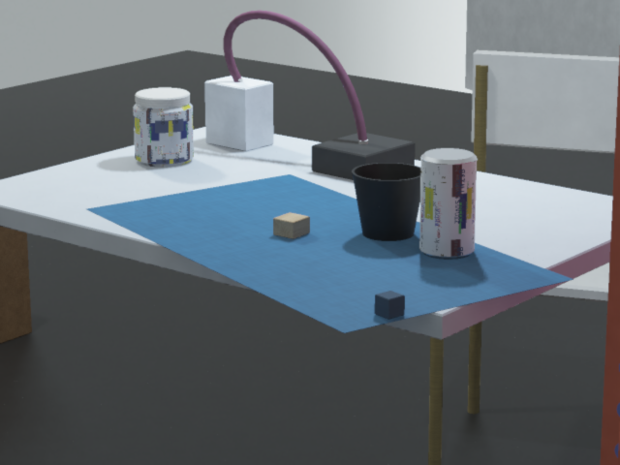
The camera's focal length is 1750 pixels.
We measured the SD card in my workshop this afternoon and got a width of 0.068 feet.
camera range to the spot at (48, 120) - 23.3 feet.
